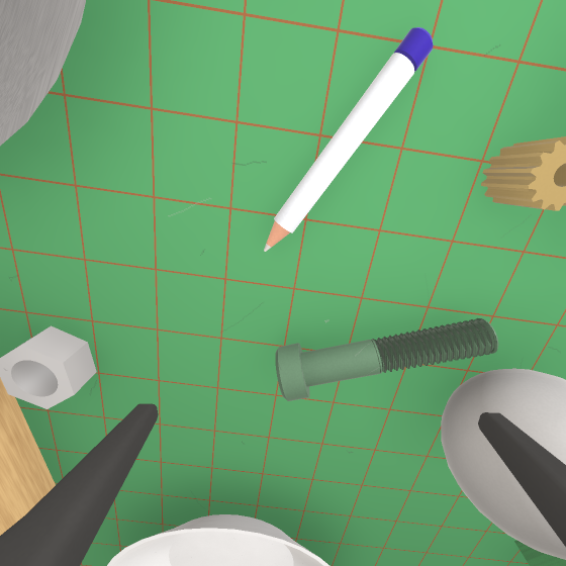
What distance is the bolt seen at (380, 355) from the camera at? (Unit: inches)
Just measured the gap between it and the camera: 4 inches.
4 inches, going by the figure you gave.
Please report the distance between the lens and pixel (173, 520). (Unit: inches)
Depth: 6.4 inches.
